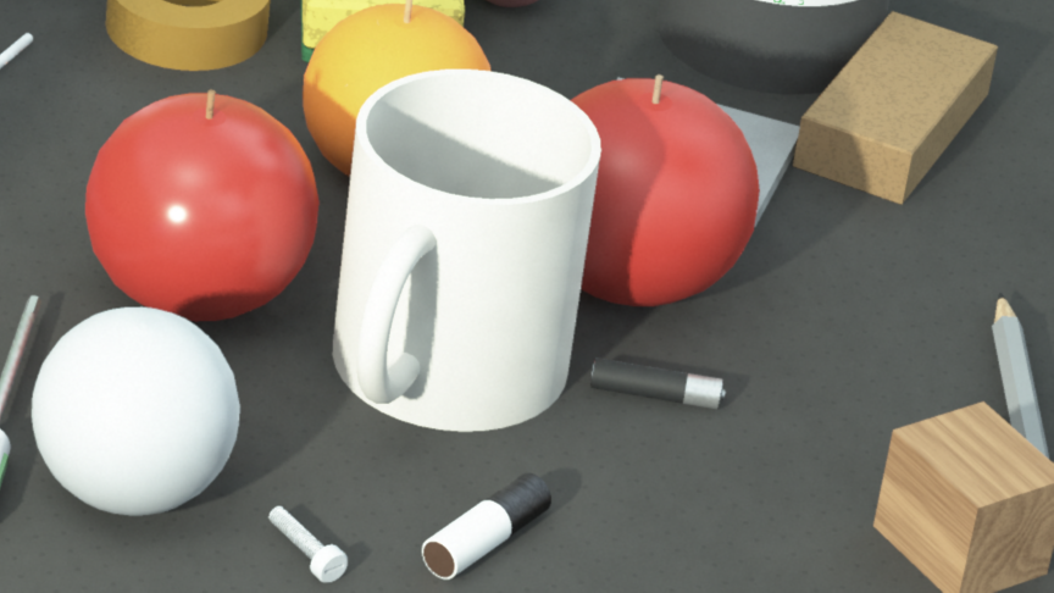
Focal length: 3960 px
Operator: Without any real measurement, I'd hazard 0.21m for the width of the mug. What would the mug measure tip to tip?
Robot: About 0.12m
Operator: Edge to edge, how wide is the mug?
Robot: About 0.08m
